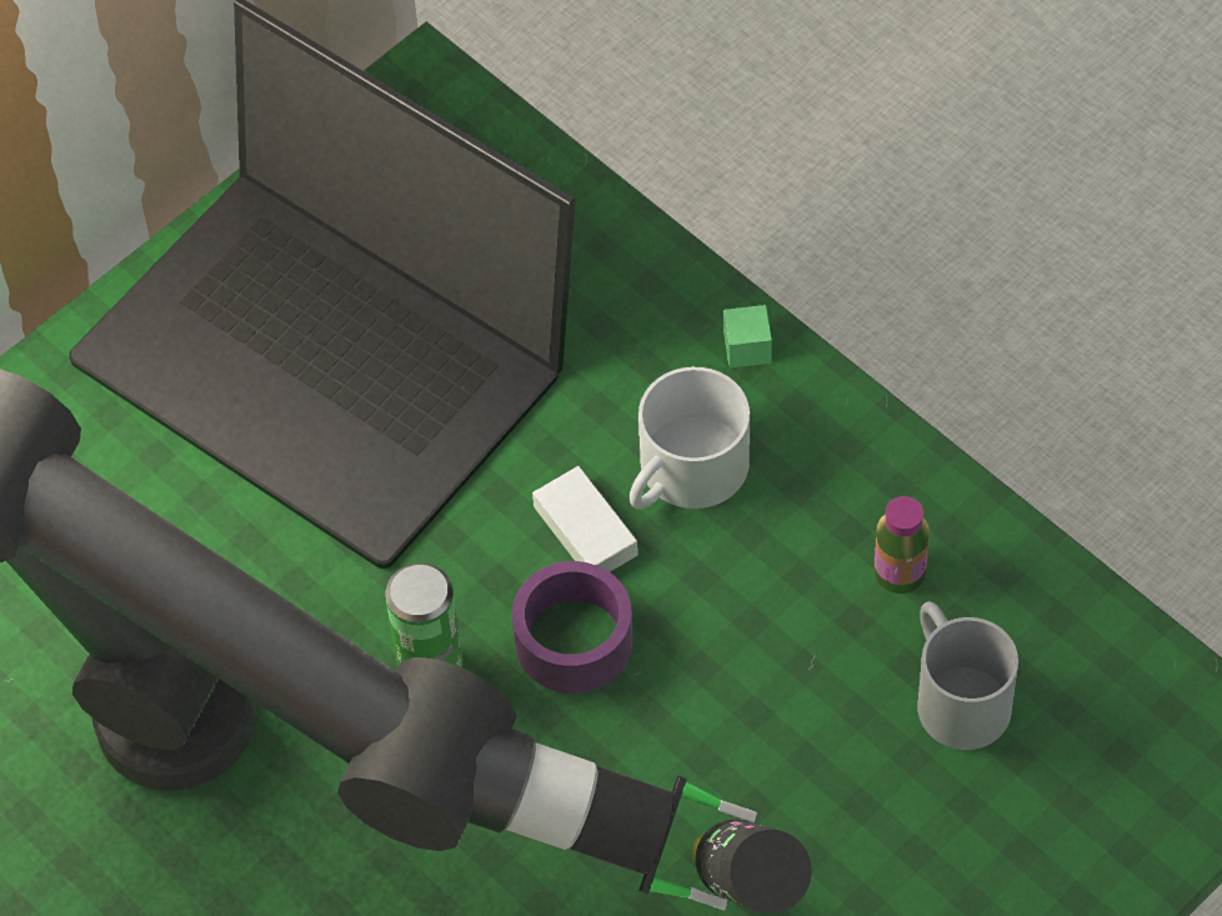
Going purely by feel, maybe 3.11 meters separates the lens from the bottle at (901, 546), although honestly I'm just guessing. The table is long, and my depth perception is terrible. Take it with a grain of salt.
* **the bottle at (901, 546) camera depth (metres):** 2.94
